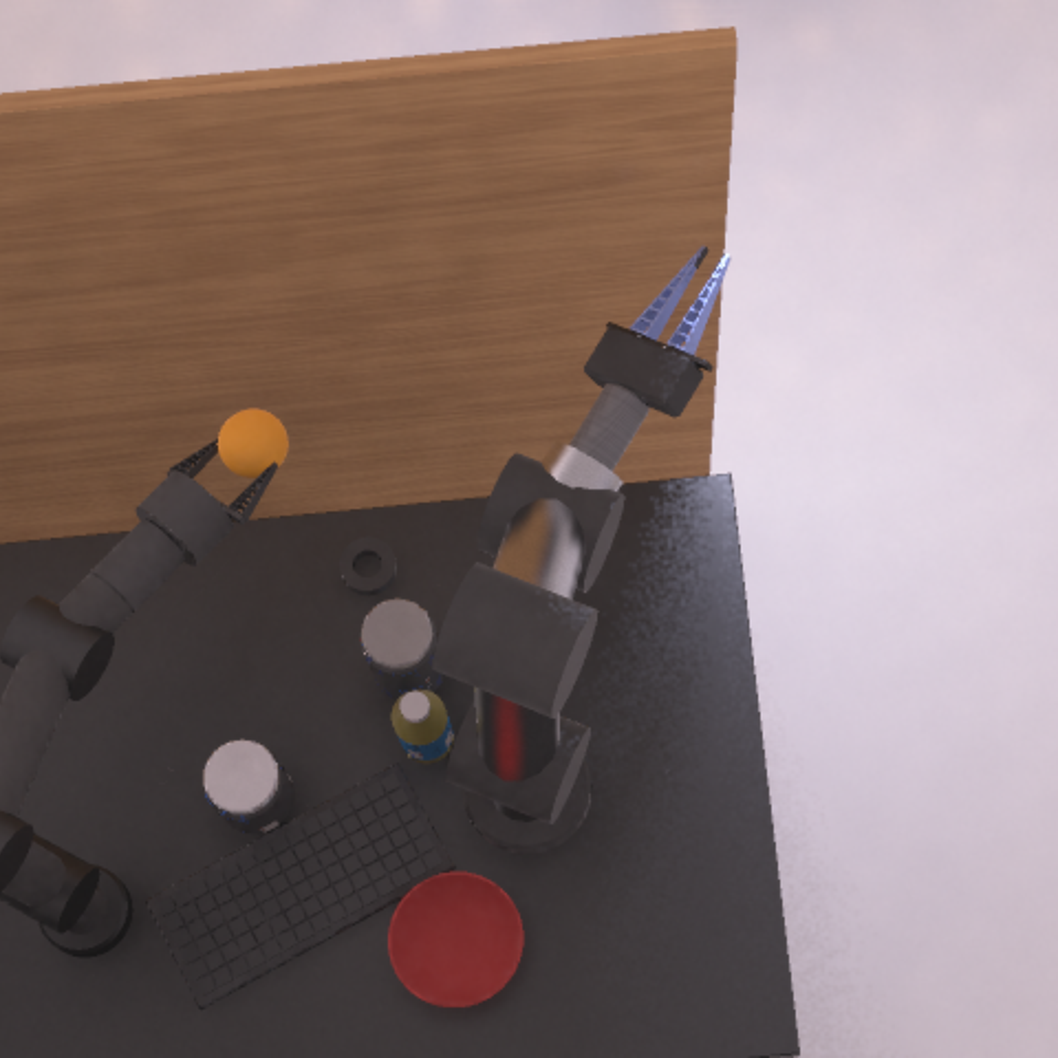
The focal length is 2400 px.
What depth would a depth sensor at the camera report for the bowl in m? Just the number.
2.51

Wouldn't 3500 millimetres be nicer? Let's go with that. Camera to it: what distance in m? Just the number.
2.51

